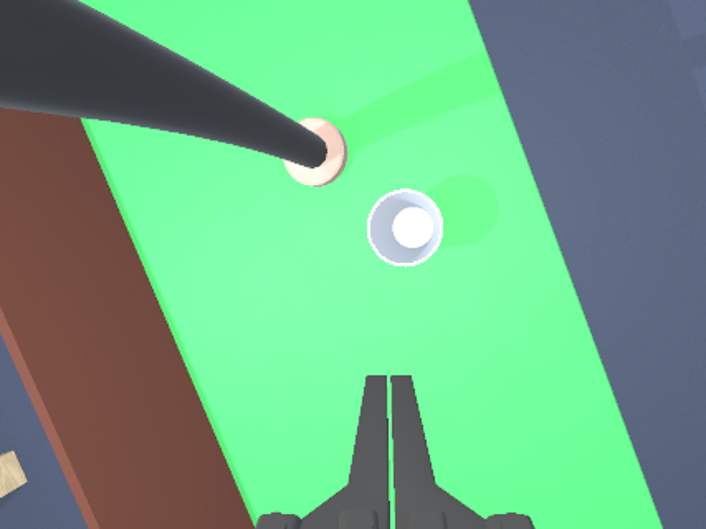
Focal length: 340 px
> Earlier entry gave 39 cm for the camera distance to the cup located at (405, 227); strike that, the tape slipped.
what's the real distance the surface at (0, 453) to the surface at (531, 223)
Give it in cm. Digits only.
288
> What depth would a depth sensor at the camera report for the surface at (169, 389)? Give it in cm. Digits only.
63
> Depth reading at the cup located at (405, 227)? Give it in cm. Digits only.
46.4
